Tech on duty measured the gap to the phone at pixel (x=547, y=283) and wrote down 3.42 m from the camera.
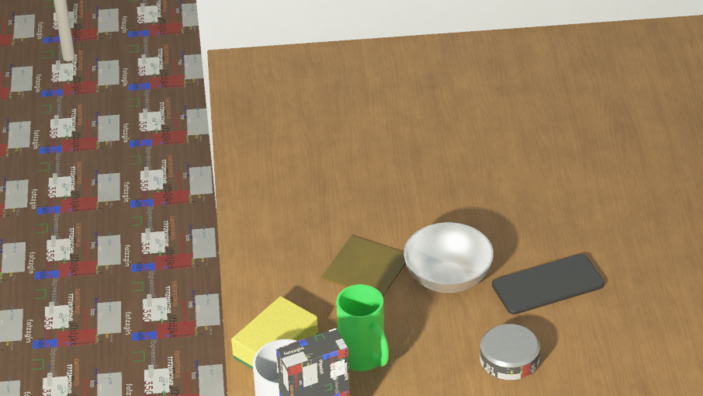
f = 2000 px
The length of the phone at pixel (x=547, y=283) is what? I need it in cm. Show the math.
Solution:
Distance = 342.0 cm (given)
Endpoints: (499, 298), (595, 269)
Apparent size = √((595 - 499)² + (298 - 269)²) = 100 px
Physical size = distance · apparent size / focal length = 342.0 · 100 / 2000 = 17.1 cm
